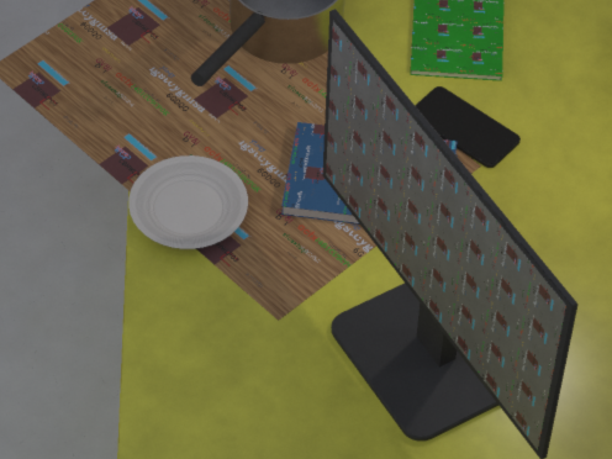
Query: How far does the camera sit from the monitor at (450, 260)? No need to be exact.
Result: 2.6 metres.
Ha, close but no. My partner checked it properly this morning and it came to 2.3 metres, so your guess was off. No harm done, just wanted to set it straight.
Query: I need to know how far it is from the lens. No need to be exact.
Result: 2.3 metres.
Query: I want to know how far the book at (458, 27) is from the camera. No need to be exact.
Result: 2.8 metres.
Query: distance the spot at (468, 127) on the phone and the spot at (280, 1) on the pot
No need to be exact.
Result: 0.3 metres.
